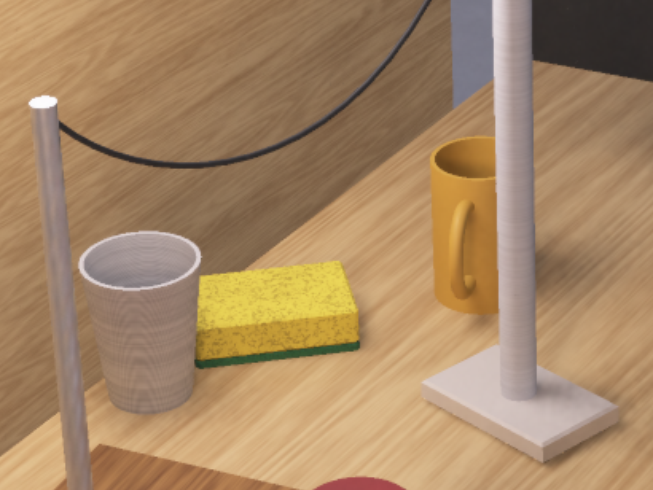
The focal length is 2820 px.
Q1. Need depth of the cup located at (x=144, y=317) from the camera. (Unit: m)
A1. 1.78

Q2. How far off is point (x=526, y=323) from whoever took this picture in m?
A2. 1.77

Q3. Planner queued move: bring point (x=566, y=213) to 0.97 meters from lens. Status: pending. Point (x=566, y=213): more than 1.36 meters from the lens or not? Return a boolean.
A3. true

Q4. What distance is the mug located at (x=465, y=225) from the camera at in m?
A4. 1.87

